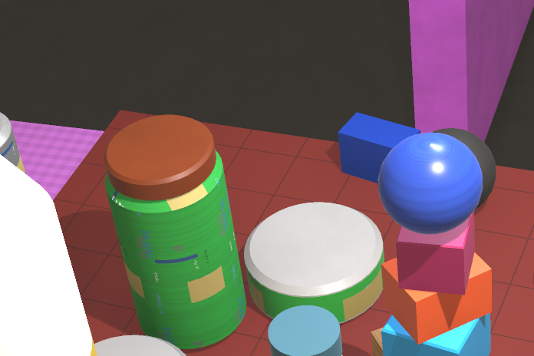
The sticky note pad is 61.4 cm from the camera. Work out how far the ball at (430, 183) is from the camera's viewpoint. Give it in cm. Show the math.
Real size ≈ 4.4 cm
Endpoints: (378, 183), (482, 183)
Apparent size = 482 - 378 = 104 px
Focal length ≈ 1340 px
Distance from the camera = focal length * real size / apparent size = 1340 * 4.4 / 104 = 56.7 cm
